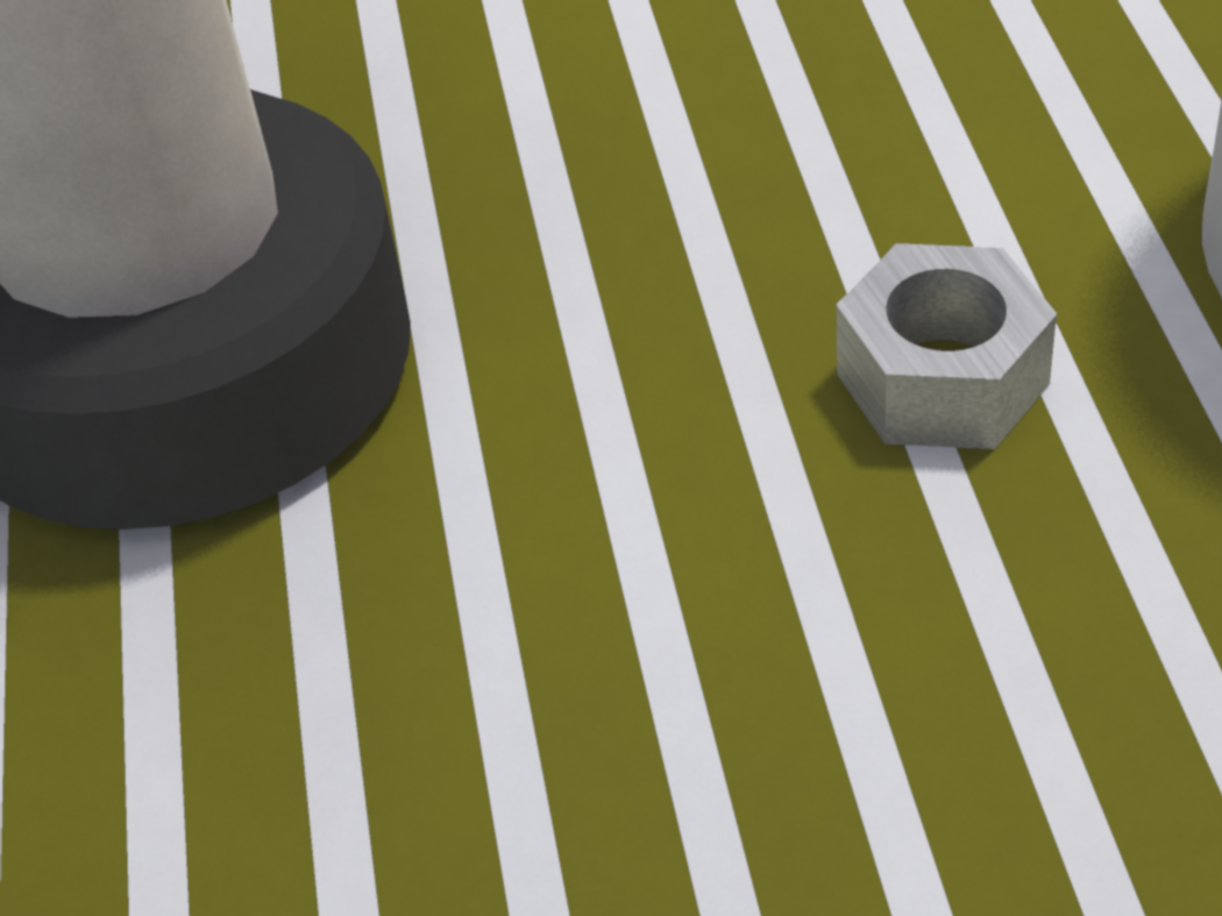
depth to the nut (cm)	36.2
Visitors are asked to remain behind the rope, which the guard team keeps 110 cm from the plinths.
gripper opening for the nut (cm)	3.7
